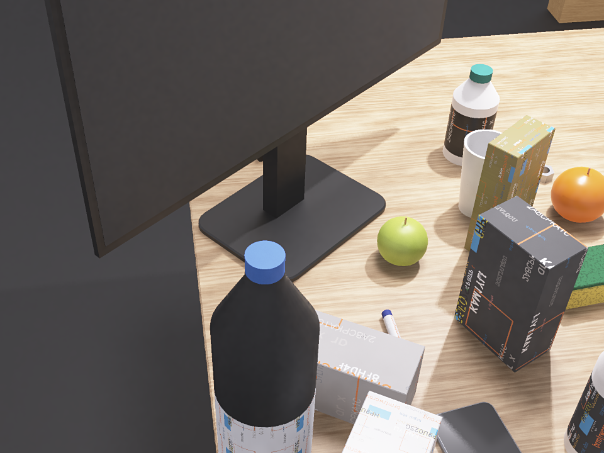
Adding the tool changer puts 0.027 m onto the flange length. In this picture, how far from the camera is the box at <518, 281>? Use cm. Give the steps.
Actual size: about 11.2 cm
Edge pixels: (466, 265), (567, 303)
Size in the image = sqrt((567 - 466)^2 + (303 - 265)^2) = 108 px
Focal length: about 810 px
Distance from the camera = focal length * actual size / size in the image = 810 * 11.2 / 108 = 84.0 cm
